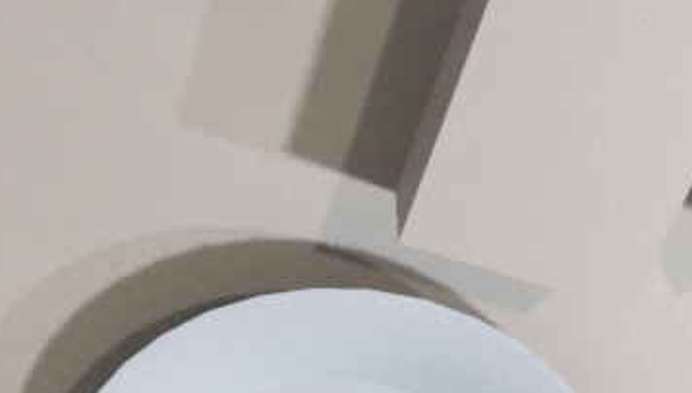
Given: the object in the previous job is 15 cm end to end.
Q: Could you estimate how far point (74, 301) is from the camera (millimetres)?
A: 306
